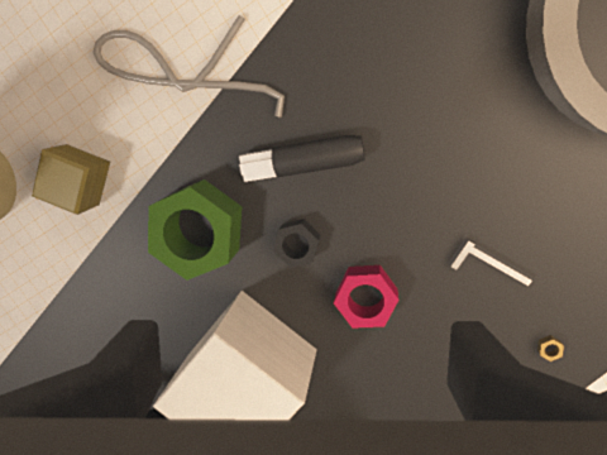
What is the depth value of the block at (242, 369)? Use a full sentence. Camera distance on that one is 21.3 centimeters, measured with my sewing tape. The block at (242, 369) has a depth from the camera of 21.3 centimeters.
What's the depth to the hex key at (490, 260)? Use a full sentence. The range from the camera to the hex key at (490, 260) is 23 centimeters.
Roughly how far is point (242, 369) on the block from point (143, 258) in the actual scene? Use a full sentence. Point (242, 369) on the block and point (143, 258) are 8 centimeters apart.
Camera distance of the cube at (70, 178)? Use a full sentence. Along the camera's viewing axis, the cube at (70, 178) is 22.7 centimeters out.
